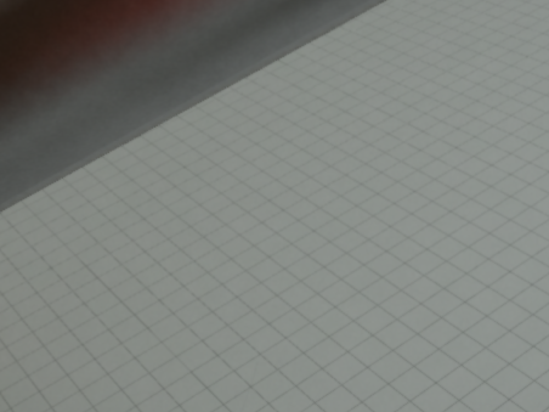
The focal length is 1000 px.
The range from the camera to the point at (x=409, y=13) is 82.2 centimetres.
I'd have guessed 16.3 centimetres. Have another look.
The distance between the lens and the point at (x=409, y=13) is 82.2 centimetres.
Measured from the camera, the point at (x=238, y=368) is 51.7 centimetres away.
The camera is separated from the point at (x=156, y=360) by 53.6 centimetres.
